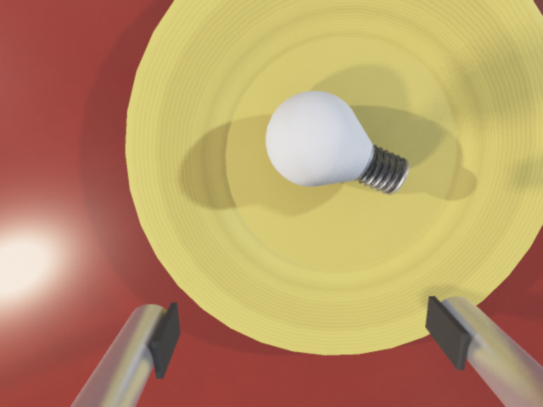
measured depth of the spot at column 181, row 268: 157 millimeters
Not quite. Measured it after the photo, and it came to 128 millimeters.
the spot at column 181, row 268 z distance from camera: 128 millimeters
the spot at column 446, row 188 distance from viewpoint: 132 millimeters
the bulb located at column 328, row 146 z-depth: 97 millimeters
